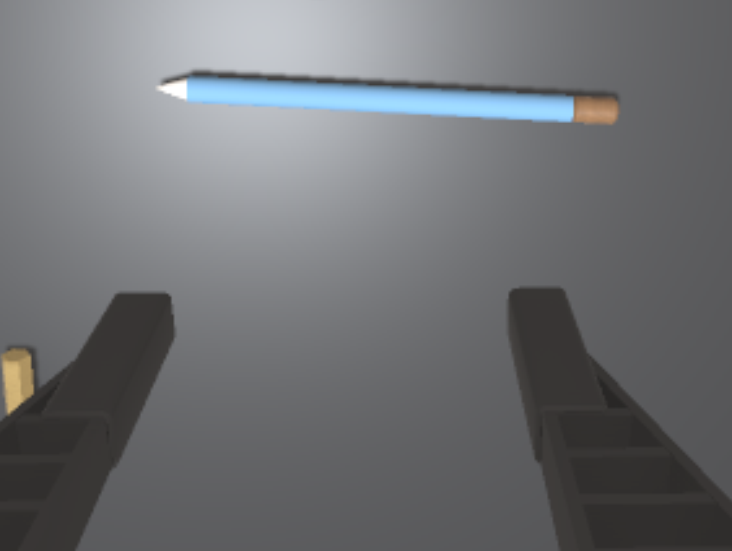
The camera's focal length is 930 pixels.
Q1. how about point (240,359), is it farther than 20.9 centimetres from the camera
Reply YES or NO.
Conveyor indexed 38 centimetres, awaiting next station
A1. YES.

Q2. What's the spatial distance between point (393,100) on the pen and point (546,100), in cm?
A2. 4.4 centimetres.

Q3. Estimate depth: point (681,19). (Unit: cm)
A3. 25.6 centimetres.

